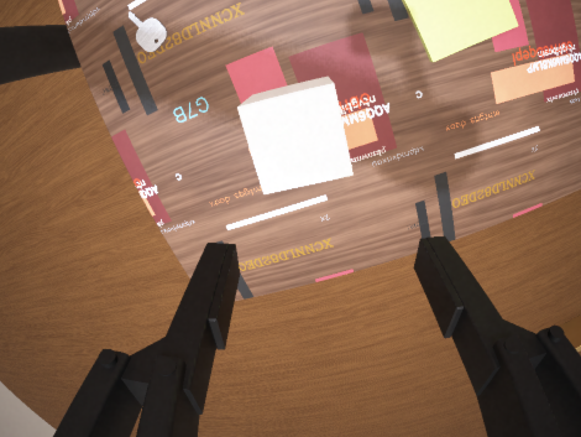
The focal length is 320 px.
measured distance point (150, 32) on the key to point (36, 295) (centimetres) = 203.1
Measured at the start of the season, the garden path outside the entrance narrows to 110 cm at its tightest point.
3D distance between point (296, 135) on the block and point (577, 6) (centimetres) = 32.2
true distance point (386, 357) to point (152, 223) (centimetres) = 128.7
